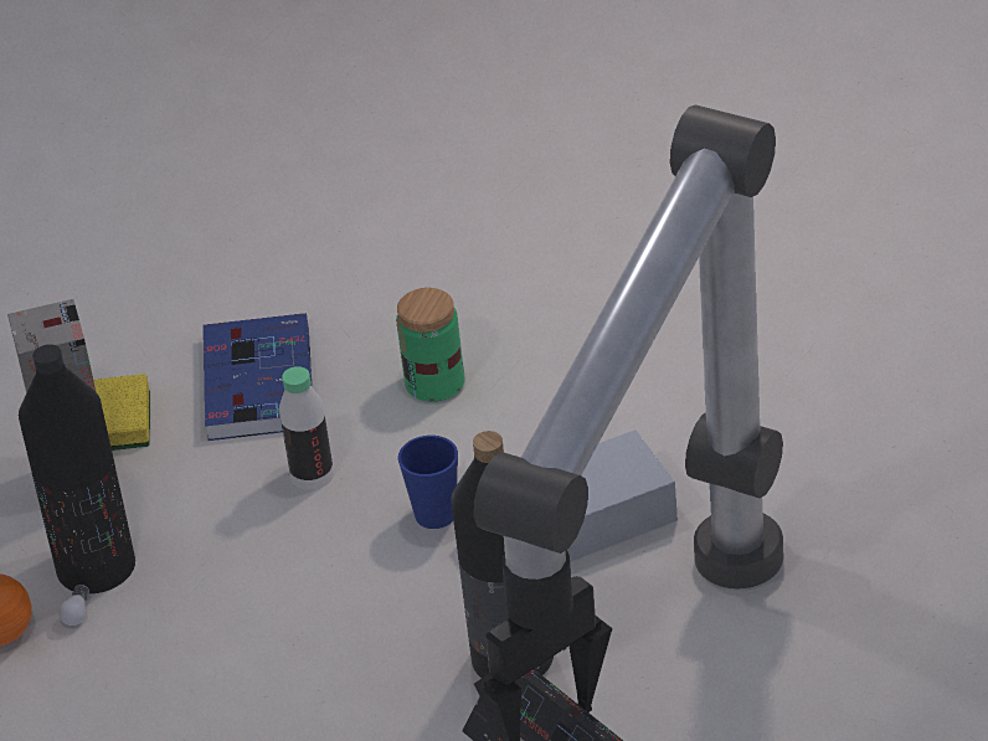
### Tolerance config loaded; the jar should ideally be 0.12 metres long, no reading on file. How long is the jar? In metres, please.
Roughly 0.13 metres.

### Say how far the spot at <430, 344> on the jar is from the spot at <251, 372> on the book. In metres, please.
Roughly 0.23 metres.

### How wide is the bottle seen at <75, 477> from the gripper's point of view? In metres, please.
Roughly 0.09 metres.

